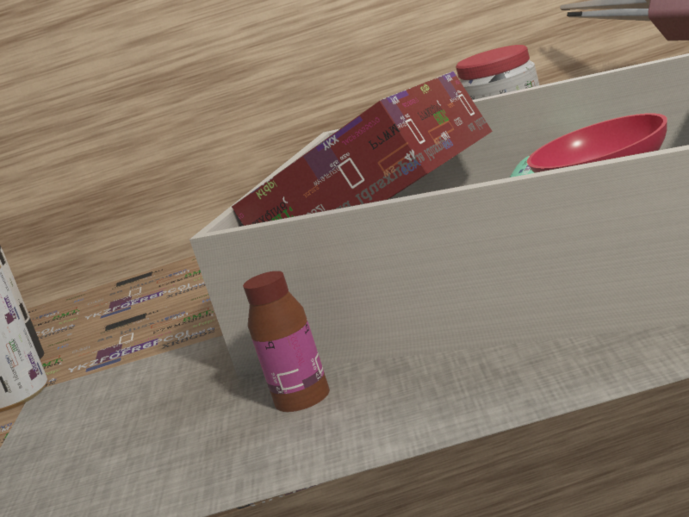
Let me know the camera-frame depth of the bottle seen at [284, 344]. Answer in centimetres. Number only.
74.2
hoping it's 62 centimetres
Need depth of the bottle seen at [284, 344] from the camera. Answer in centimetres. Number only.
74.2
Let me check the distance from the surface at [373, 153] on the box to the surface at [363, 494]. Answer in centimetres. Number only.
79.3
